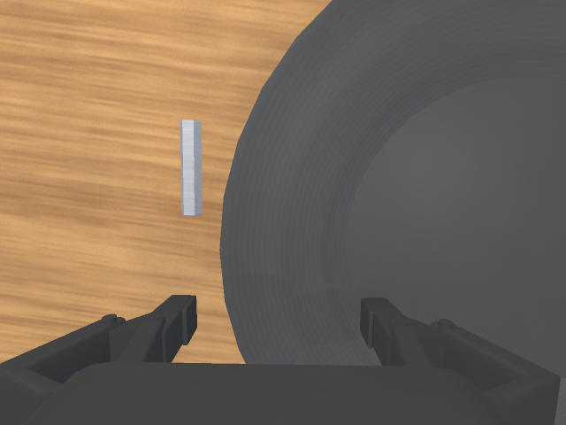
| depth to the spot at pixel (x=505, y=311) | 5.7 inches |
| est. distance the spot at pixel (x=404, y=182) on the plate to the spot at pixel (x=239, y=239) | 3 inches |
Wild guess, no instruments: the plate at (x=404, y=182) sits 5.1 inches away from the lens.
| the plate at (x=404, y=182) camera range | 5.4 inches |
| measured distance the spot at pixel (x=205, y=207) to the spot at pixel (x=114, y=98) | 2.4 inches |
